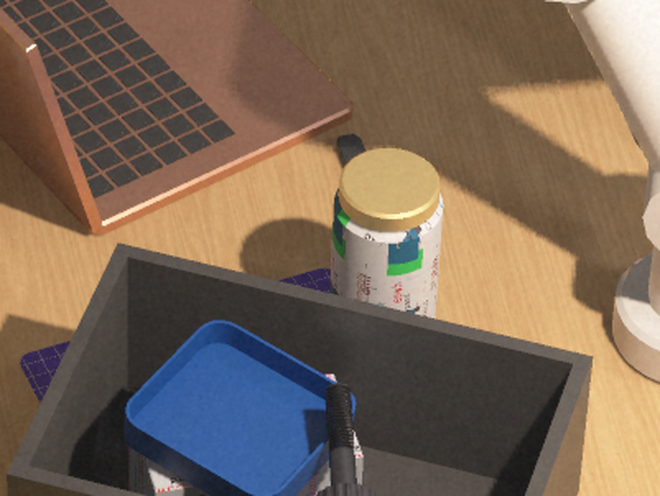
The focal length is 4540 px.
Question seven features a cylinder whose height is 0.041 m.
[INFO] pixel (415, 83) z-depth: 3.1 m.
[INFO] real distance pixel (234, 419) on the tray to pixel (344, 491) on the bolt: 0.1 m.
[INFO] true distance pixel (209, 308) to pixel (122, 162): 0.2 m.
